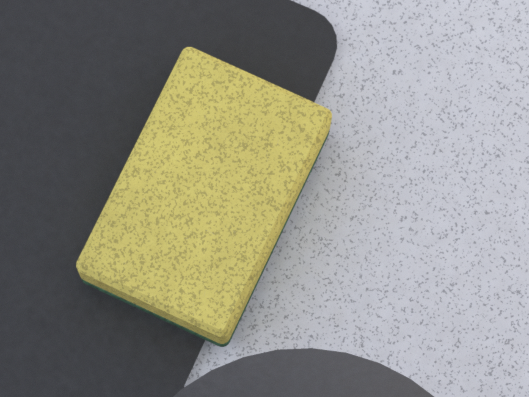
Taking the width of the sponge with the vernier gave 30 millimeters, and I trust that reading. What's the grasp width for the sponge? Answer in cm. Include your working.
True span = 3.0 cm (given)
There's nothing to calculate: the width is 3.0 cm.
